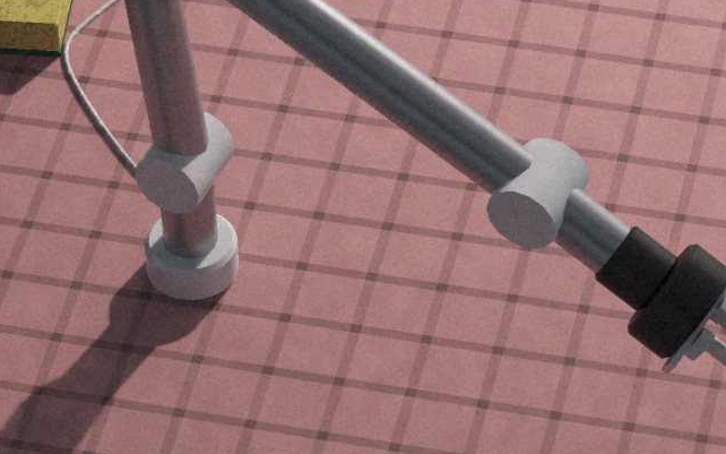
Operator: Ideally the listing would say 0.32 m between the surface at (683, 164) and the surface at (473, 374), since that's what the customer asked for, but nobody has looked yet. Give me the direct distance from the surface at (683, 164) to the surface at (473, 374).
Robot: It comes to 0.29 m.
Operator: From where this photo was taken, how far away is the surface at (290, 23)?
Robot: The surface at (290, 23) sits about 3.13 m away.
